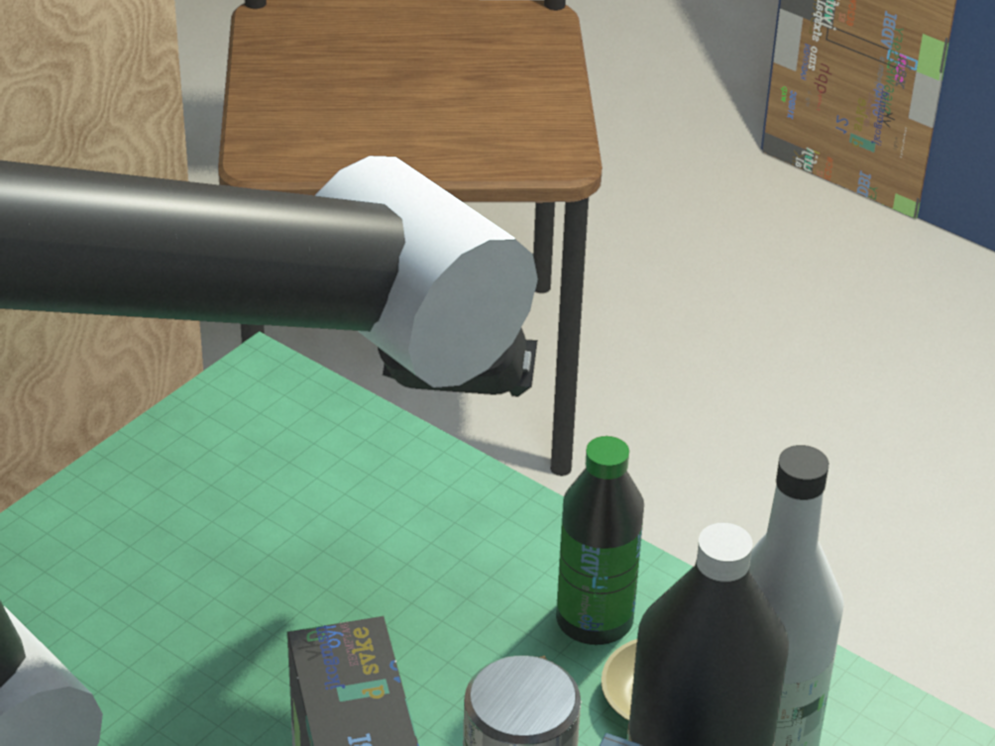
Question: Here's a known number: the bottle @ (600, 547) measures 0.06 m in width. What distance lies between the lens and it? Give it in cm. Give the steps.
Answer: Real size: about 6.0 cm (given)
Edge pixels: (561, 537), (640, 543)
Apparent size = sqrt((640 - 561)^2 + (543 - 537)^2) = 79 px
Focal length: about 2160 px
Depth = focal length * real size / apparent size = 2160 * 6.0 / 79 = 164.1 cm
